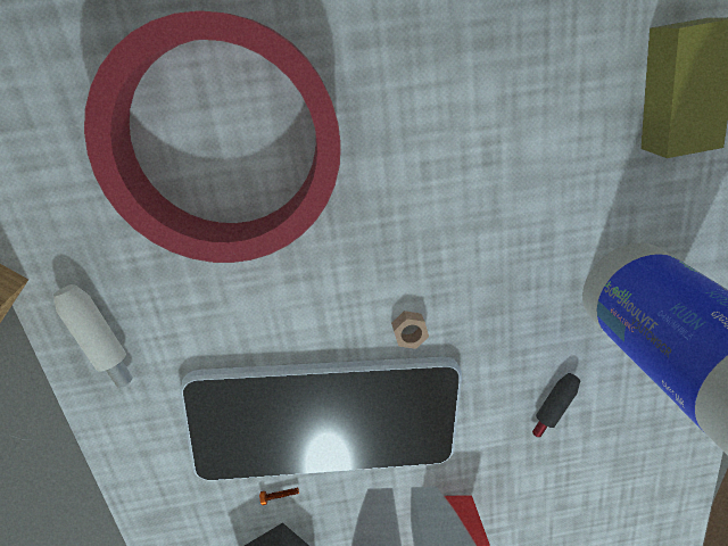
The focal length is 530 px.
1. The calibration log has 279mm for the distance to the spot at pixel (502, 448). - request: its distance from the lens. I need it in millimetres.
Depth: 279mm.
